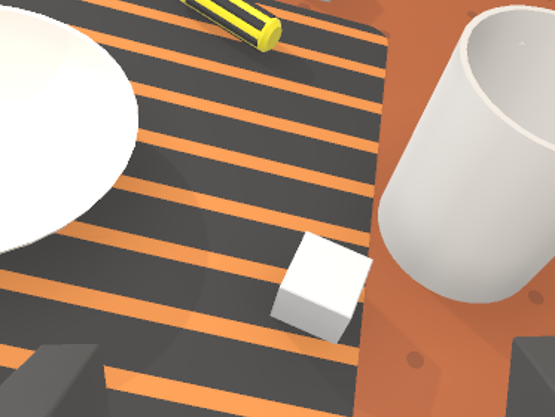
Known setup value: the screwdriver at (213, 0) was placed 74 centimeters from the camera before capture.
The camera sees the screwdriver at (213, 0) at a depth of 74 centimeters.
